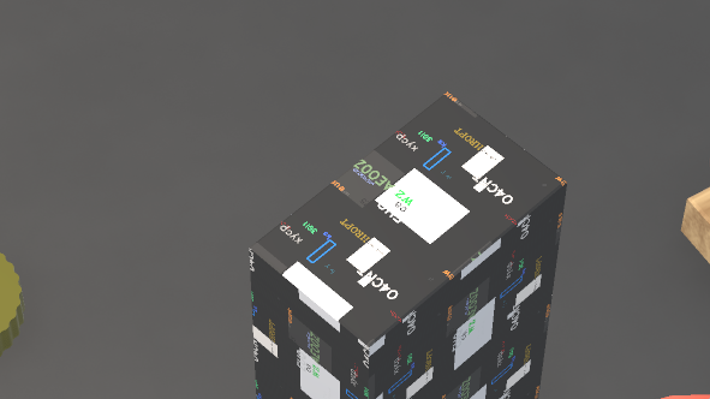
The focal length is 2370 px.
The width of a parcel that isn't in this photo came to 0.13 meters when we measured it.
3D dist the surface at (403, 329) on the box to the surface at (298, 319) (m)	0.04
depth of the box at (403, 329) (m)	0.82
